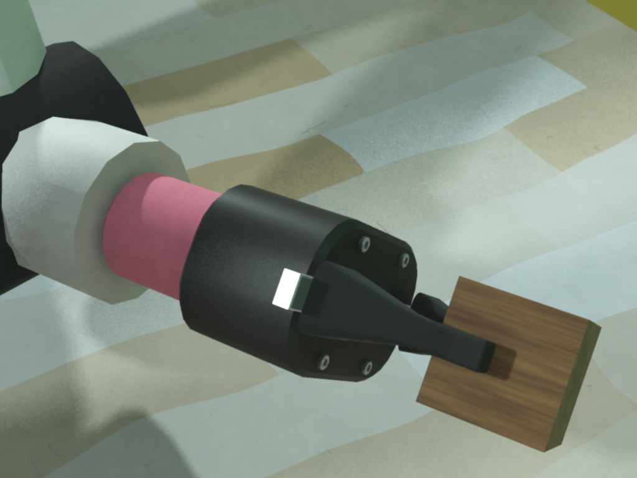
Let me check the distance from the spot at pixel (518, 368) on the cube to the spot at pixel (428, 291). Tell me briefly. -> Close to 0.211 meters.
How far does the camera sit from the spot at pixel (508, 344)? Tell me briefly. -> 0.278 meters from the camera.
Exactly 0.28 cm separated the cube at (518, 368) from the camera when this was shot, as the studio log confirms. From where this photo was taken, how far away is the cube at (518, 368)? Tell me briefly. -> I think there's been a mix-up: it looks like 0.276 meters, not 0.28 cm.
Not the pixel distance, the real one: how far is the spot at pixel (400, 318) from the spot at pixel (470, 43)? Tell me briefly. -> Straight line: 0.432 meters.
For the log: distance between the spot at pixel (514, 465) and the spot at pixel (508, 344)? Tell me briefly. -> Somewhere around 0.149 meters.
